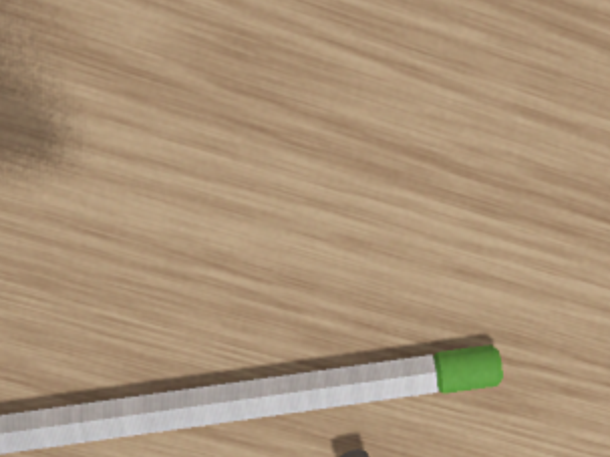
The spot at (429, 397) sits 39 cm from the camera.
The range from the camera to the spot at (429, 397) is 39 cm.
